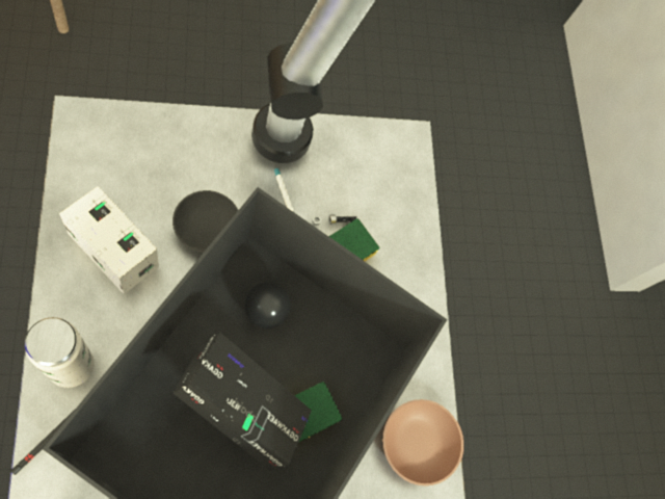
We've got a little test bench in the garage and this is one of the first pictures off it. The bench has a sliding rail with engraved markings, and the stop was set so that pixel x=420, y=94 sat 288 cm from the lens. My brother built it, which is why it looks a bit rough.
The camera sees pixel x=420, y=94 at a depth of 288 cm.
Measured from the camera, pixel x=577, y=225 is 281 cm away.
